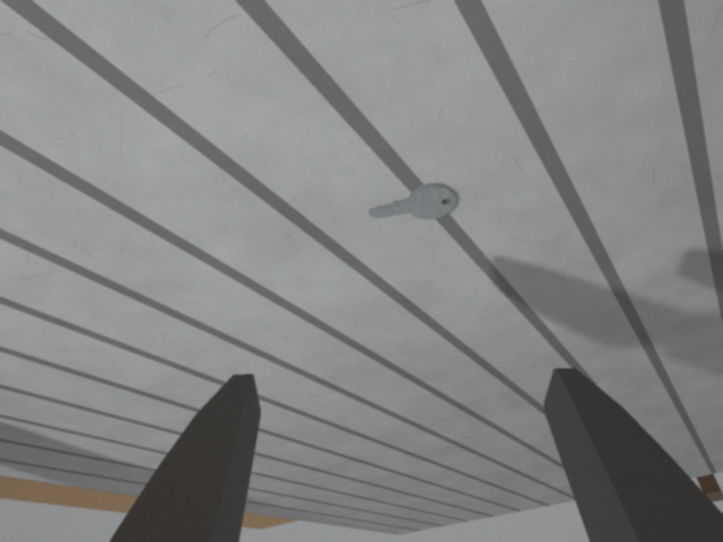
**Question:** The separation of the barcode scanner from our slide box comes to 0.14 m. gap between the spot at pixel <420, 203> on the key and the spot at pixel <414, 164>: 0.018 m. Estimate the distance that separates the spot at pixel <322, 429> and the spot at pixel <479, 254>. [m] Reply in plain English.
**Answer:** I get 0.227 m.

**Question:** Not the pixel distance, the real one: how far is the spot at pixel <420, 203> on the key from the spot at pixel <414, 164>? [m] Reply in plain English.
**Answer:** 0.018 m

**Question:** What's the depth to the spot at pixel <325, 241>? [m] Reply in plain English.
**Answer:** That's 0.203 m.

